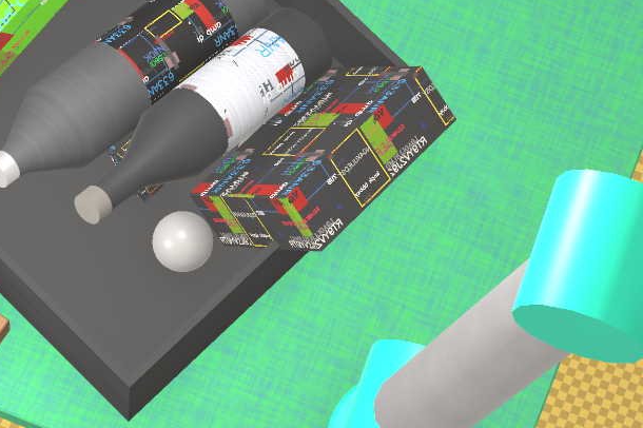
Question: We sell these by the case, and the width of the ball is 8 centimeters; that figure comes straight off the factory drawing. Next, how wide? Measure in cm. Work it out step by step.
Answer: True span ≈ 8.0 cm (your figure)
There's nothing to calculate: the width is 8.0 cm.
